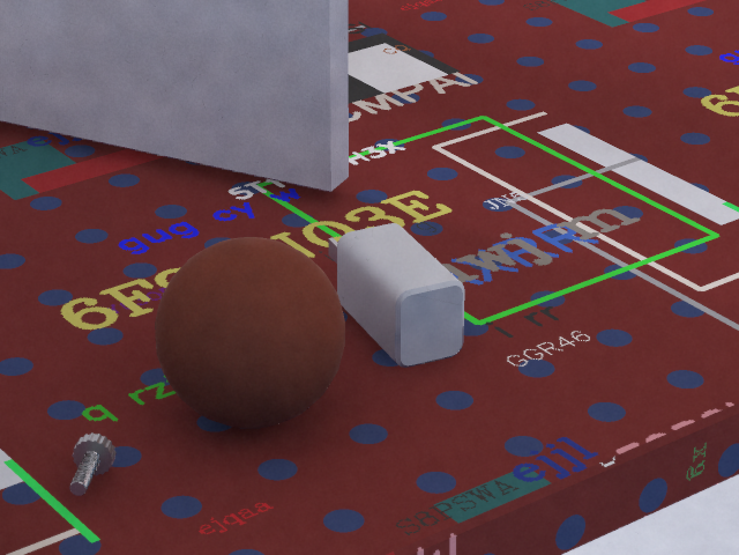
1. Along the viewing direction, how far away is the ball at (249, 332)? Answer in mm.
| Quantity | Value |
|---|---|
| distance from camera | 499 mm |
499
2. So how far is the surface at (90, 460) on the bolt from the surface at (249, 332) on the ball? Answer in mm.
47
